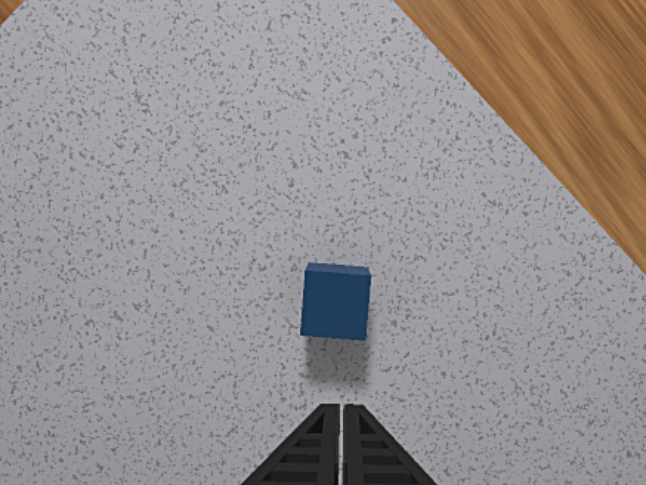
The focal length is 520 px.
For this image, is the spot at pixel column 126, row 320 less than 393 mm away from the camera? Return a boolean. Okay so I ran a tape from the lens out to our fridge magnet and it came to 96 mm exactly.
true
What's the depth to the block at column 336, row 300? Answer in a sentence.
Seen from the camera, the block at column 336, row 300 lies at a depth of 216 mm.
